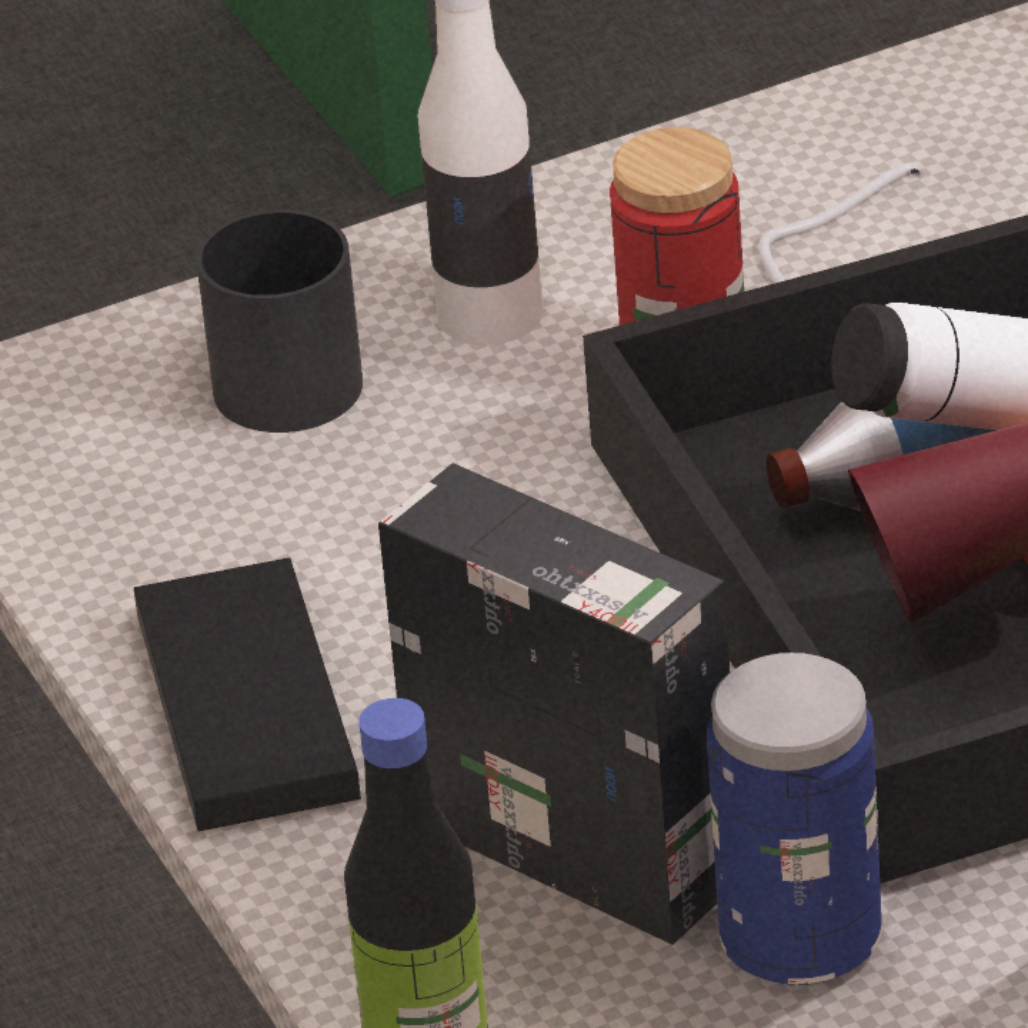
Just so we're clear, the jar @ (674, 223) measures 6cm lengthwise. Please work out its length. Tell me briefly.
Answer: 6cm.
